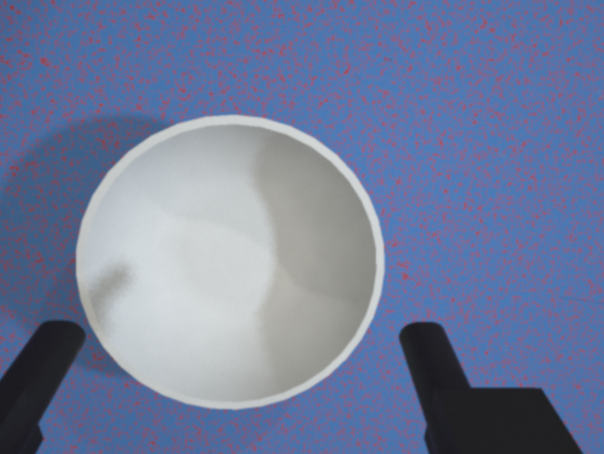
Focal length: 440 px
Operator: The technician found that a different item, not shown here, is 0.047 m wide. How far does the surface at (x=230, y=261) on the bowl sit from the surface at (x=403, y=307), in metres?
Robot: around 0.082 m
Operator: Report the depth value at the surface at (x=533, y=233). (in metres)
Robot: around 0.207 m
